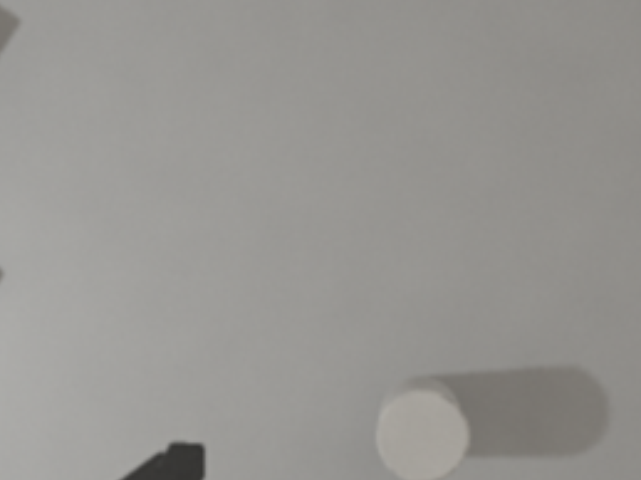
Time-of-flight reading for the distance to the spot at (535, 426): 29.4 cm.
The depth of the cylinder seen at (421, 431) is 25.6 cm.
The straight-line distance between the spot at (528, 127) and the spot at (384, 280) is 6.7 cm.
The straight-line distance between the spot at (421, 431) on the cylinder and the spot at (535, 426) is 5.6 cm.
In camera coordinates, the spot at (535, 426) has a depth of 29.4 cm.
